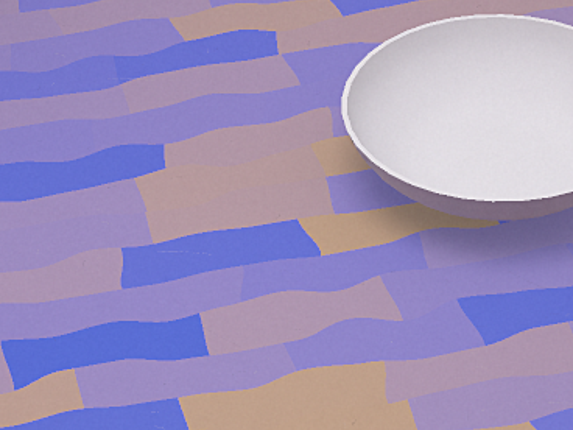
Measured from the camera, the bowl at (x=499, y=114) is 4.4 ft away.
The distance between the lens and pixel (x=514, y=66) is 4.4 ft.
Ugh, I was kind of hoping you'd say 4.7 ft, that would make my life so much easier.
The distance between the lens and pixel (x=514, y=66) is 4.4 ft.
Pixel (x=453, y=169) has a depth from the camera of 4.3 ft.
